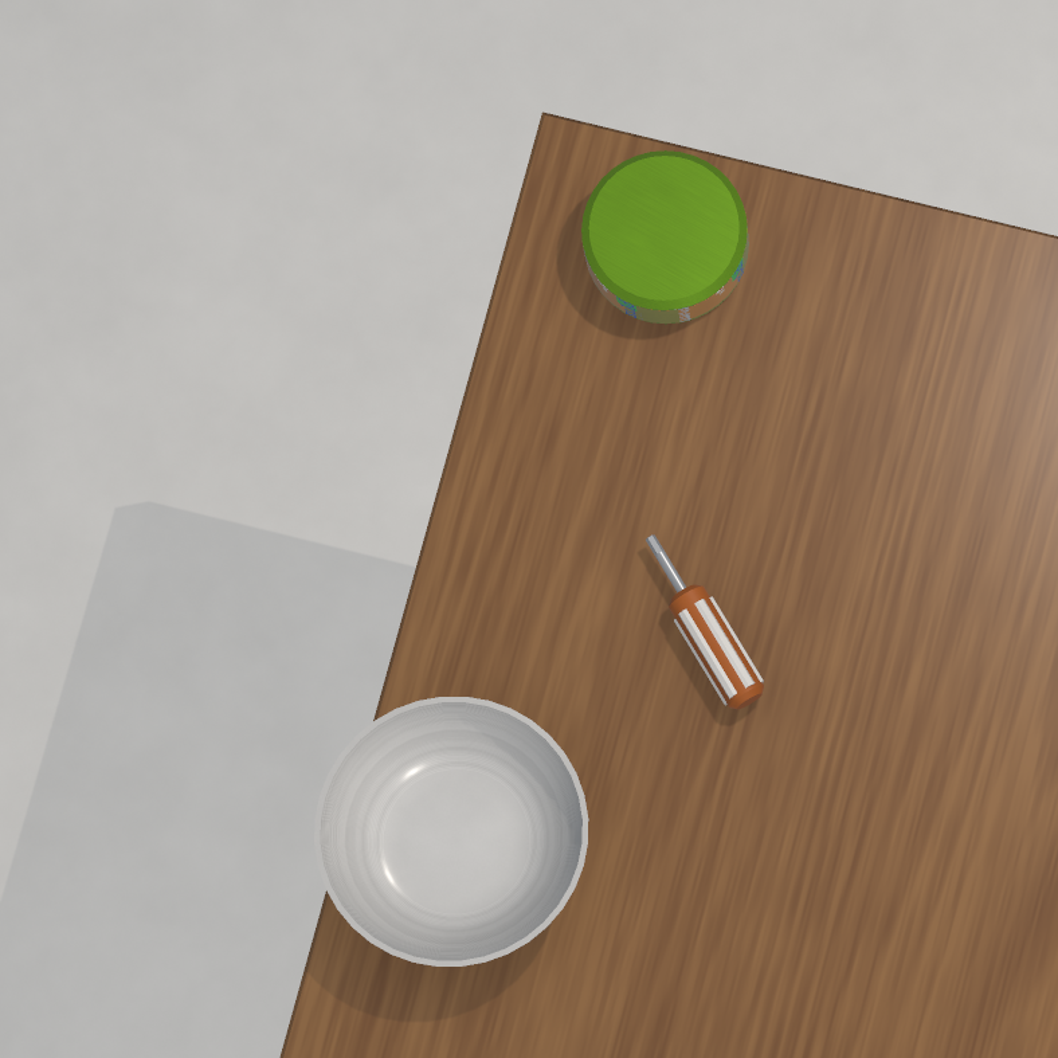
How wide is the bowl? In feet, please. 0.4 ft
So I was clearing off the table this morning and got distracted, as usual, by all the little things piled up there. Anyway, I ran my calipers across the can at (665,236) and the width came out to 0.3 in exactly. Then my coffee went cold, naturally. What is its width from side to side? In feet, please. Roughly 0.3 ft. The 0.3 in figure must have the wrong number or unit.
